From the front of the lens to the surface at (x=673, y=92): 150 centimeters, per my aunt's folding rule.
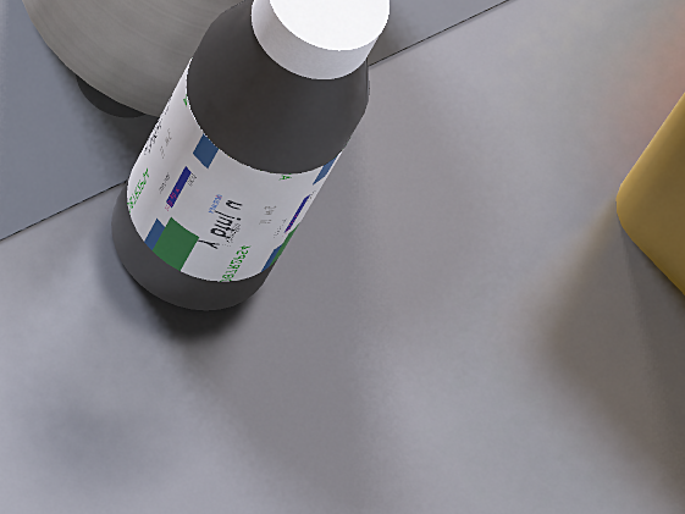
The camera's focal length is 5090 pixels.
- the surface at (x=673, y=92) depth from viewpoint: 150 centimeters
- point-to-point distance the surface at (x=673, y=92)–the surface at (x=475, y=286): 10 centimeters
